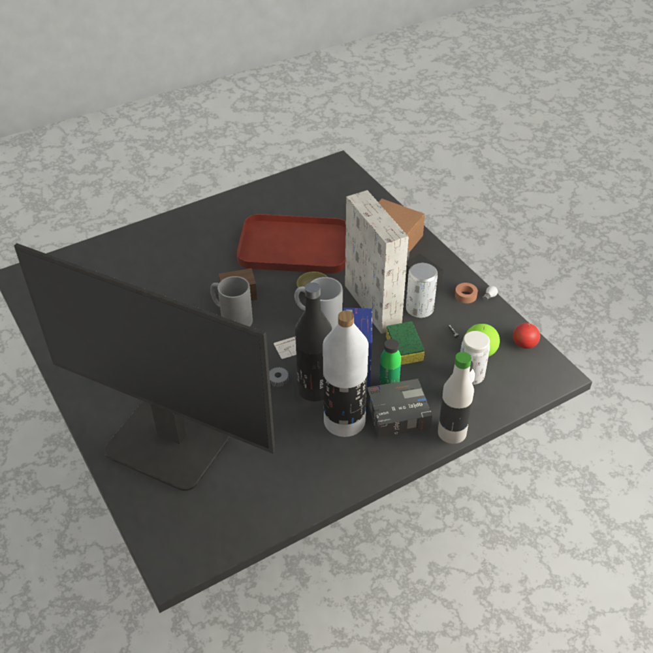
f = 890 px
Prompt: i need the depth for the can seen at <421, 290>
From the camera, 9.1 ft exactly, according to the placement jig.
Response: 9.1 ft

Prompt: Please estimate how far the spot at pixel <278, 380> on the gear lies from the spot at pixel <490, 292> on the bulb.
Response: roughly 2.5 ft

